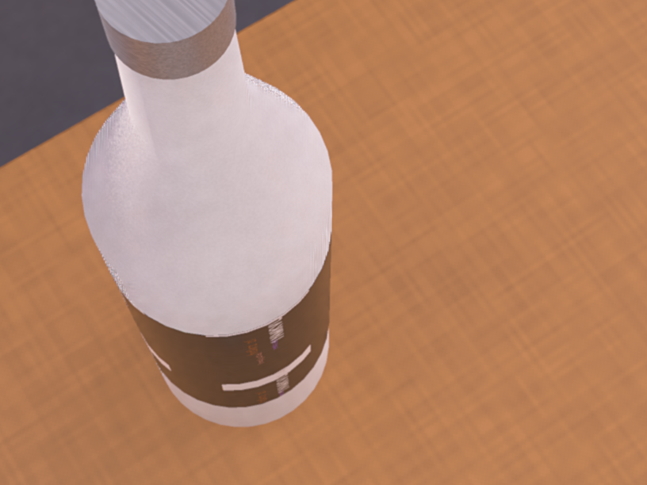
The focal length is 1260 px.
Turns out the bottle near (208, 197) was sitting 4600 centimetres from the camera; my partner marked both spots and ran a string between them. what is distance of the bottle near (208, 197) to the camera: 4600 centimetres can't be right. It looks like about 33.7 centimetres.
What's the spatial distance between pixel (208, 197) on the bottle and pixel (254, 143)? around 1.9 centimetres
